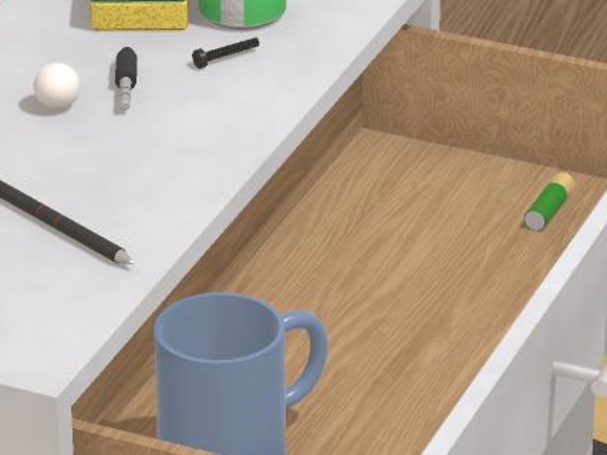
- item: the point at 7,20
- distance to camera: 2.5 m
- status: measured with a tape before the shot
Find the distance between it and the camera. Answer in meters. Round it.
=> 2.5 m
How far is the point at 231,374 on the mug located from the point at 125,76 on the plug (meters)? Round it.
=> 0.3 m
